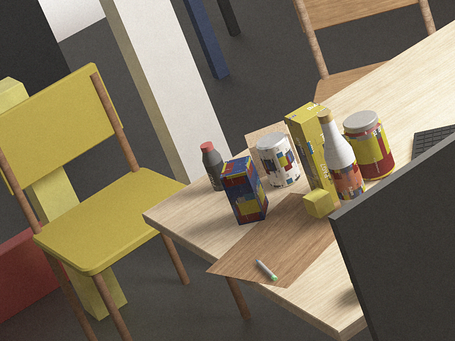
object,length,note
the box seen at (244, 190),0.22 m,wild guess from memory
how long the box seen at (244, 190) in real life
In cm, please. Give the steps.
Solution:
Distance: about 245.7 cm
Endpoints: (232, 159), (256, 221)
Size in pixels = sqrt((256 - 232)^2 + (221 - 159)^2) = 66 px
Focal length: about 1130 px
Physical size = distance * size in pixels / focal length = 245.7 * 66 / 1130 = 14.4 cm
